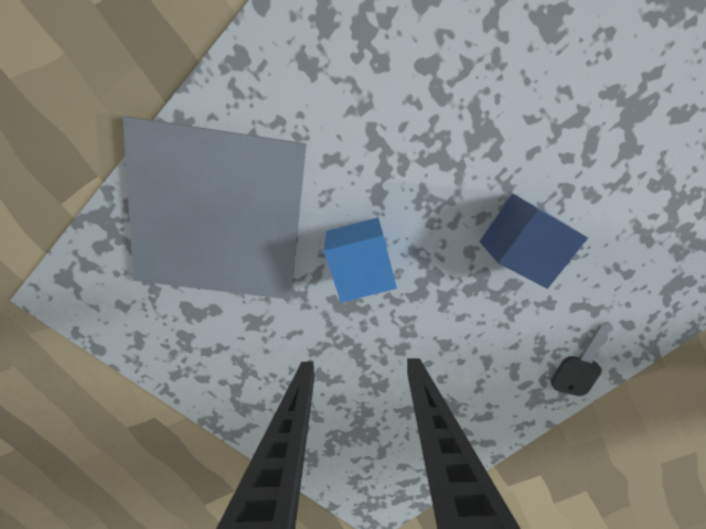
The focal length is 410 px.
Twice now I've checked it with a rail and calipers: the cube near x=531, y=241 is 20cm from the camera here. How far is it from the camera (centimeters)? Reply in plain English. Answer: That's 20cm.
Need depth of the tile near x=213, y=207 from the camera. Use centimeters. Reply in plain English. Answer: It's 21.7cm away.
